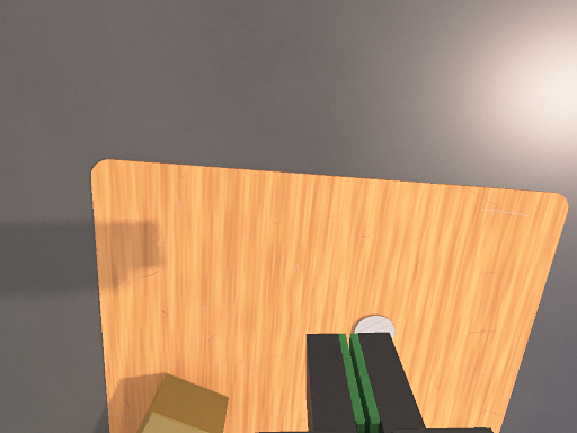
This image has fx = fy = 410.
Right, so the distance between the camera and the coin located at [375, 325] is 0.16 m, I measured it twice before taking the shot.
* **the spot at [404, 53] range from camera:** 0.13 m
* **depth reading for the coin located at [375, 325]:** 0.16 m
